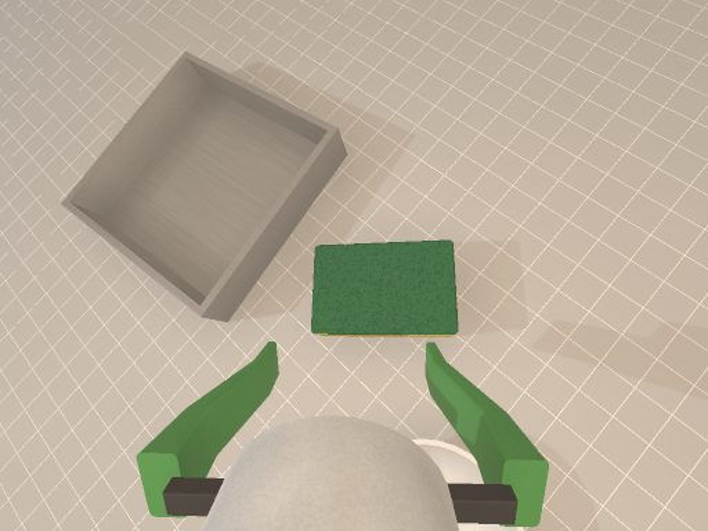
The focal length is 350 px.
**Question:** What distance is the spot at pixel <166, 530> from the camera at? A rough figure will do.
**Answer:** 25 cm

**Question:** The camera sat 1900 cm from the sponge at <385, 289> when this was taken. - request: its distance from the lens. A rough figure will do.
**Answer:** That 1900 cm doesn't fit this picture. I'd estimate 23 cm.

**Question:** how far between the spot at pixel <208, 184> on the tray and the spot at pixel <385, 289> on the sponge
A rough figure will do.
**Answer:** 19 cm

